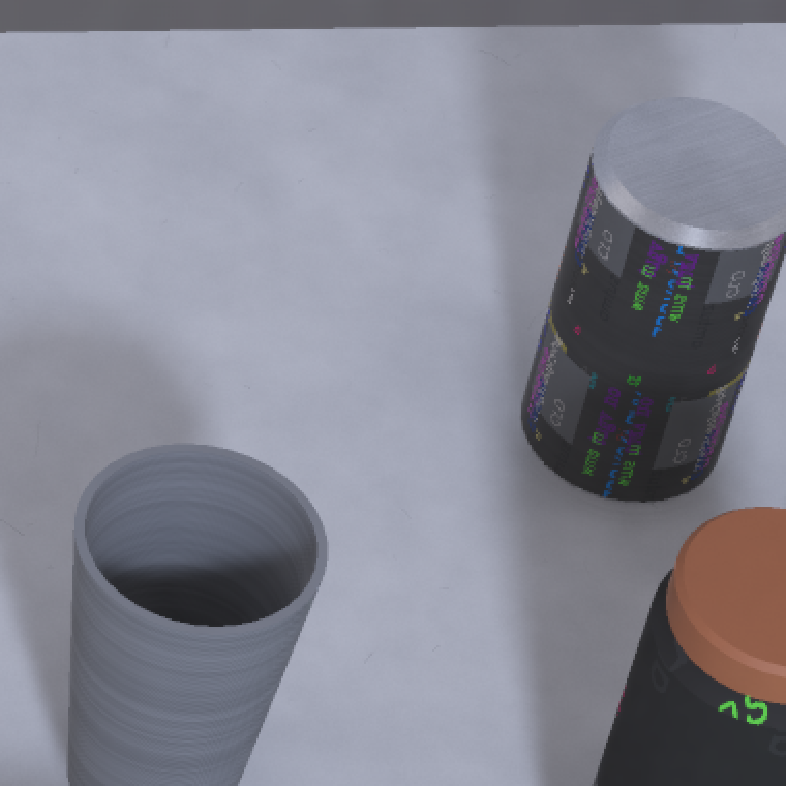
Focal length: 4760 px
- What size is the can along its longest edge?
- about 0.13 m
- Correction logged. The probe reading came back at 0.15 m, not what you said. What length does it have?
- 0.15 m
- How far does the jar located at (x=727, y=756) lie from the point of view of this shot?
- about 1.48 m
